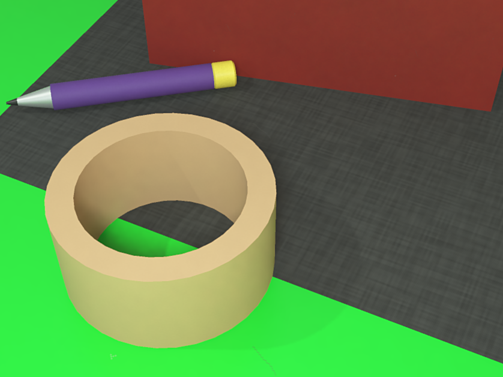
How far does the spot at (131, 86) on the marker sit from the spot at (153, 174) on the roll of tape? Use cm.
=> 8
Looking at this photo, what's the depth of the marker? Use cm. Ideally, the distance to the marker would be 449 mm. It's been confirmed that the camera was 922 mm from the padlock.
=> 46.8
